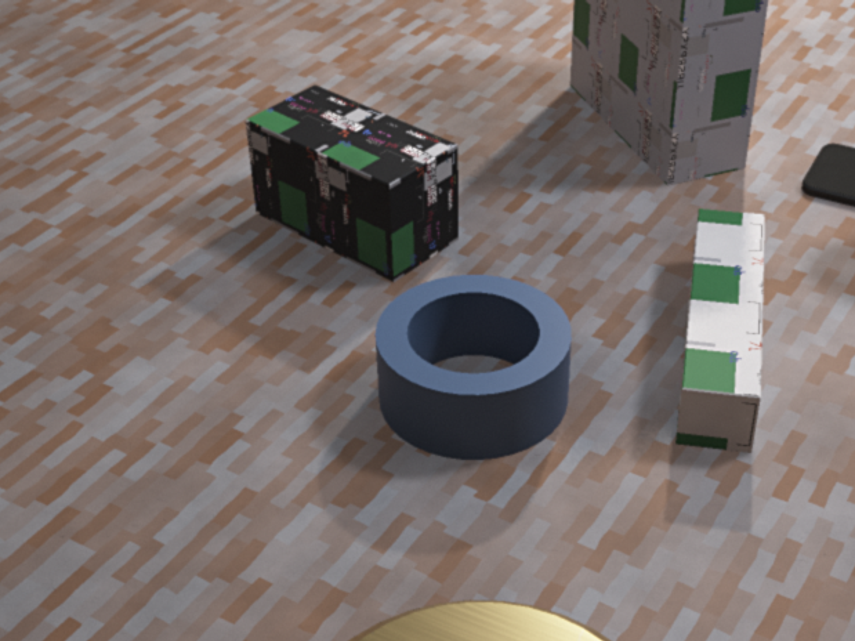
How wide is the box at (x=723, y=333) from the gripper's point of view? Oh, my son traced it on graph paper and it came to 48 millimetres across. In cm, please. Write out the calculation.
True size ≈ 4.8 cm, as given
There's nothing to calculate: the width is 4.8 cm.
